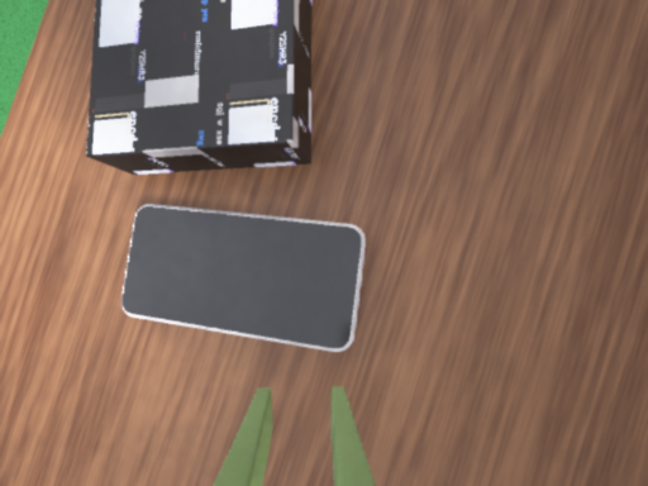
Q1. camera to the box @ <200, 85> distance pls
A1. ~22.1 centimeters.

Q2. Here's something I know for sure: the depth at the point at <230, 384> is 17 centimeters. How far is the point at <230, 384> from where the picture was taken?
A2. 17 centimeters.

